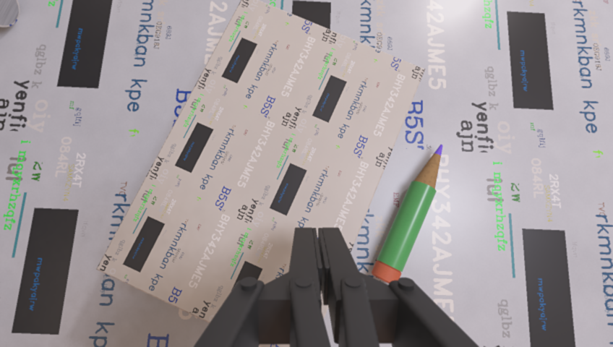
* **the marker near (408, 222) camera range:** 7.5 inches.
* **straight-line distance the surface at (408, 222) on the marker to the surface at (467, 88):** 4.3 inches.
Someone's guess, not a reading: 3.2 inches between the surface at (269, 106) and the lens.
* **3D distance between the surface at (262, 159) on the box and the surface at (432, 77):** 5.5 inches.
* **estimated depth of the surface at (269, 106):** 7 inches.
